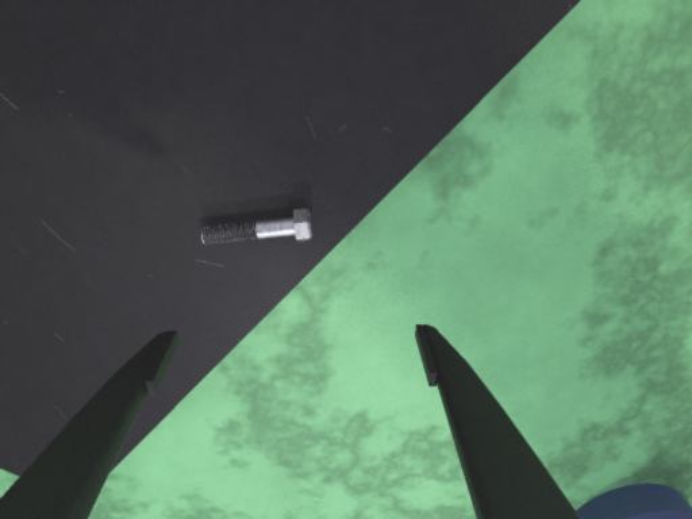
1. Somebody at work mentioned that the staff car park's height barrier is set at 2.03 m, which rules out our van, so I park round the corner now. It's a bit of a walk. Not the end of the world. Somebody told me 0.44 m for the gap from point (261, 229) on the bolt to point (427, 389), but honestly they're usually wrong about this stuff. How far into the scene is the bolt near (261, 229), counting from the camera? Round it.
0.19 m
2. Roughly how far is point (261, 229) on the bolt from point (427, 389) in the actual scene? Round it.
0.13 m
